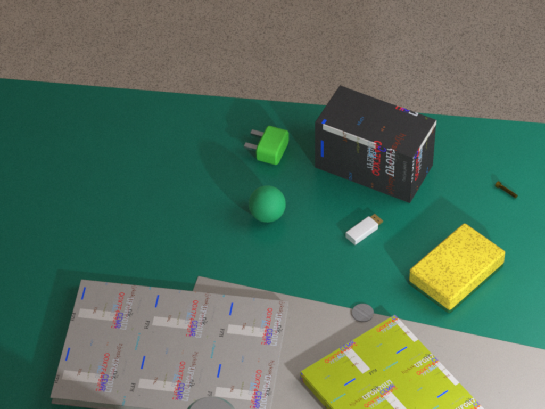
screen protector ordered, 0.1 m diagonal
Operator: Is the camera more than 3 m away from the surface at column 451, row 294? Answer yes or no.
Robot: no
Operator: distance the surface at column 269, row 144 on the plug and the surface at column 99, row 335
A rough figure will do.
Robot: approx. 0.3 m
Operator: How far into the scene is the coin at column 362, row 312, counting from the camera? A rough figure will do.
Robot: approx. 2.1 m
